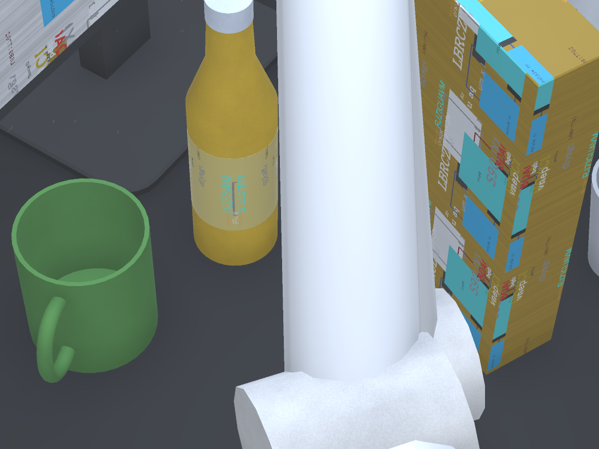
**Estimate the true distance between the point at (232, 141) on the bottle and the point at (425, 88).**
roughly 13.5 centimeters

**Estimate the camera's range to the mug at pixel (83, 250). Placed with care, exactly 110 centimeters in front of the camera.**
The camera is 110 centimeters from the mug at pixel (83, 250).

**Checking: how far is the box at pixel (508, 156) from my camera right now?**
Depth: 91.9 centimeters.

